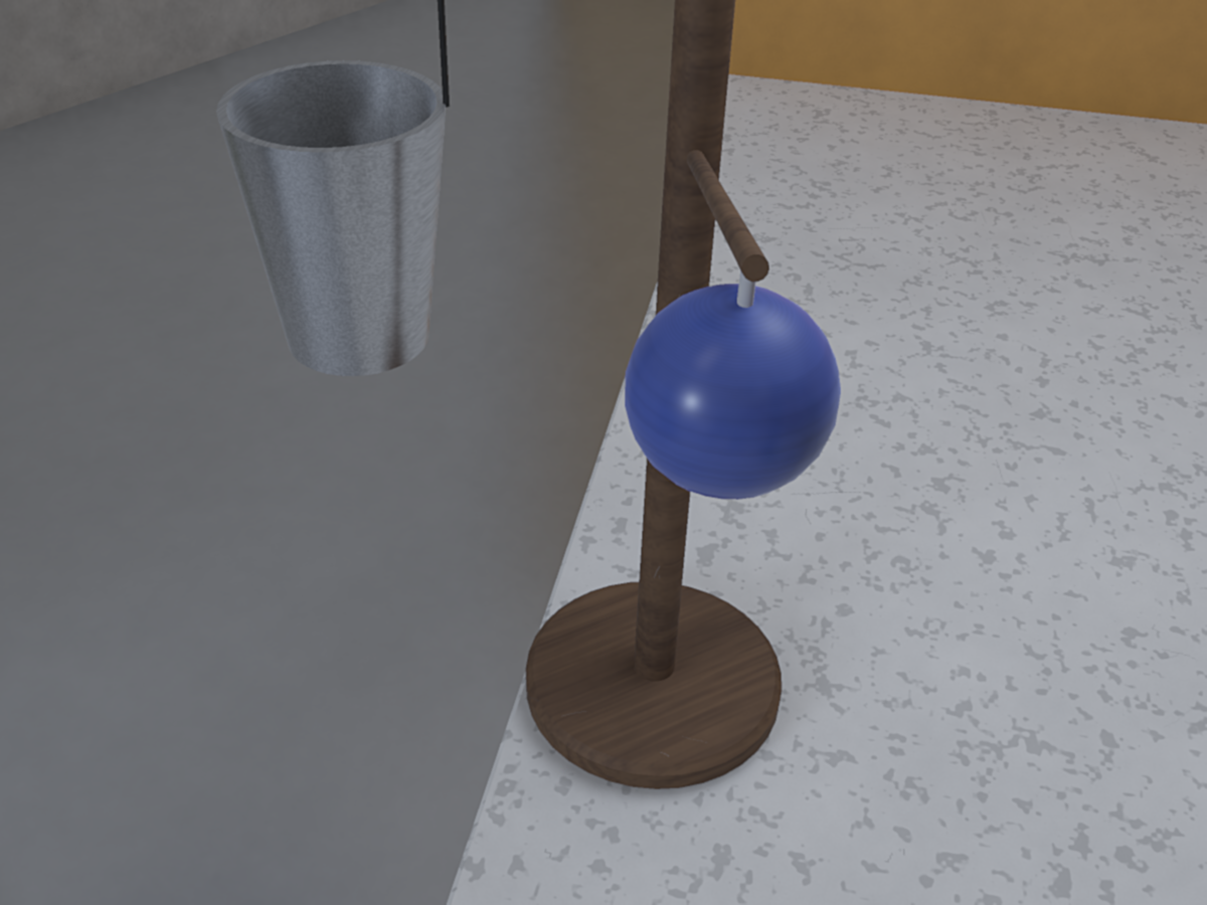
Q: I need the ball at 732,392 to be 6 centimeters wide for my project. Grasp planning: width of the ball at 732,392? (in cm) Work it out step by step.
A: Depth ~ 24.3 cm
Opposite edges: (625, 391), (840, 391)
Apparent size = 840 - 625 = 215 px
Focal length ~ 1270 px
True size = depth * apparent size / focal length = 24.3 * 215 / 1270 = 4.1 cm
